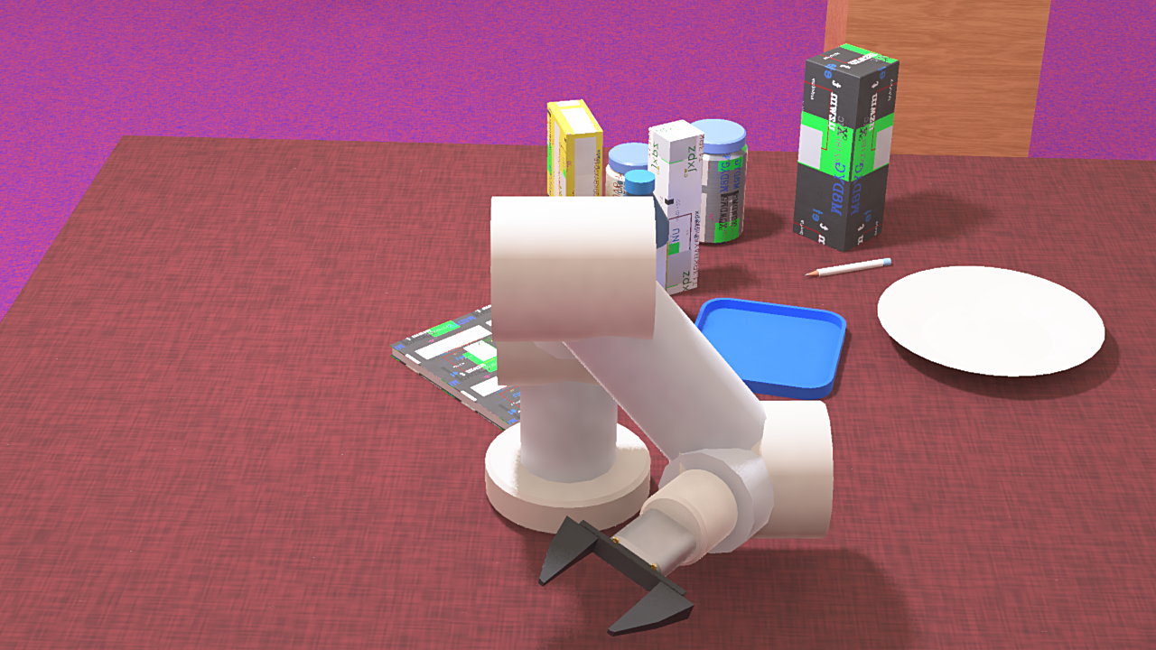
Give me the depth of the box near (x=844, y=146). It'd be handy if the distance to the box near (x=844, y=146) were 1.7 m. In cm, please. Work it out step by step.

Actual size: about 21.9 cm
Edge pixels: (833, 247), (854, 47)
Size in the image = sqrt((854 - 833)^2 + (247 - 47)^2) = 201 px
Focal length: about 1770 px
Distance = focal length * actual size / size in the image = 1770 * 21.9 / 201 = 192.9 cm
